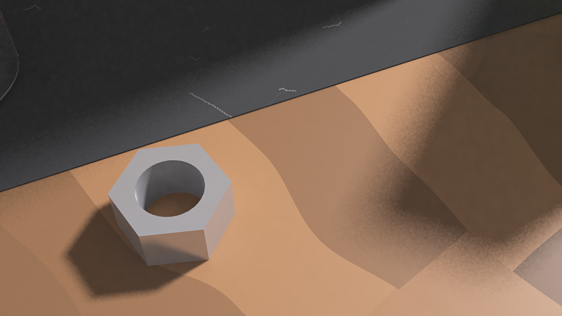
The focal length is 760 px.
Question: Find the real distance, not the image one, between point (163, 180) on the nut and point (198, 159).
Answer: Roughly 1.5 centimetres.

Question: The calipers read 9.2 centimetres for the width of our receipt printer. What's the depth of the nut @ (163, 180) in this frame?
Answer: Roughly 23.9 centimetres.

